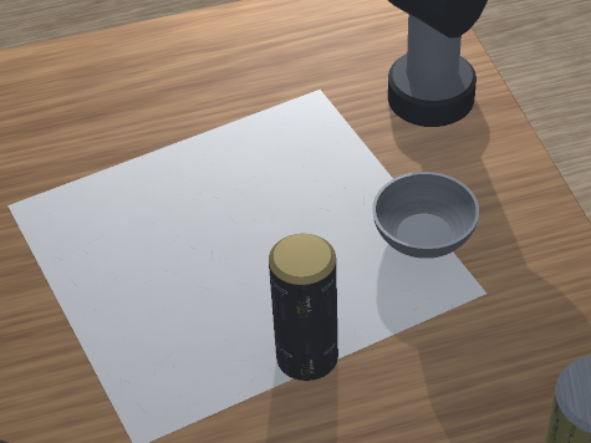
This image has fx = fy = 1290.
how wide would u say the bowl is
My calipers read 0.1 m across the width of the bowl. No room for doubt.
0.1 m wide.

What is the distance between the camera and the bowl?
1.27 m from the camera.

